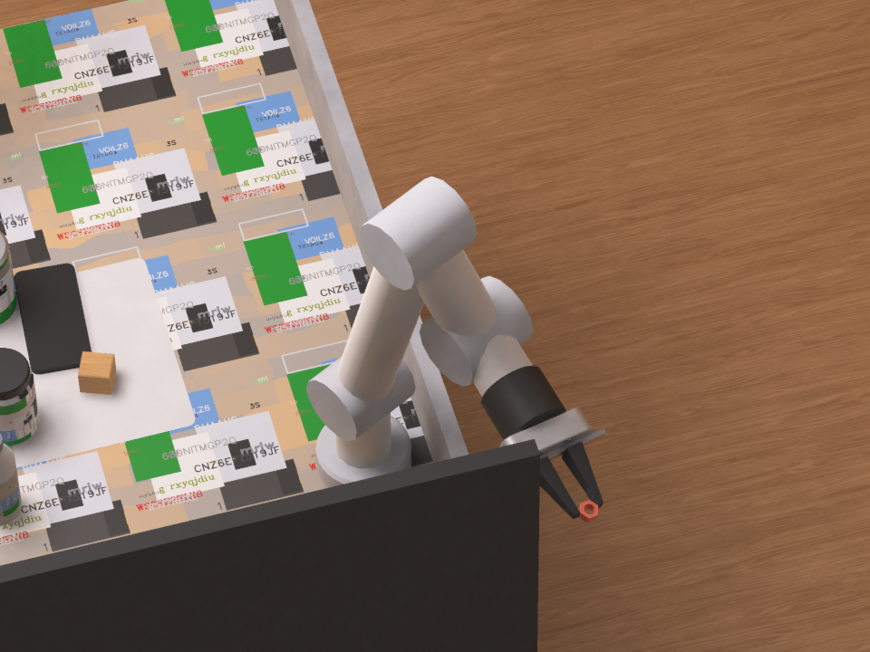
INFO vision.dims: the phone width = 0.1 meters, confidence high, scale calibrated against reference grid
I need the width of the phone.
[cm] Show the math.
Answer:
Real span ≈ 10.0 cm (as stated)
No estimate is needed, so the answer is 10.0 cm.
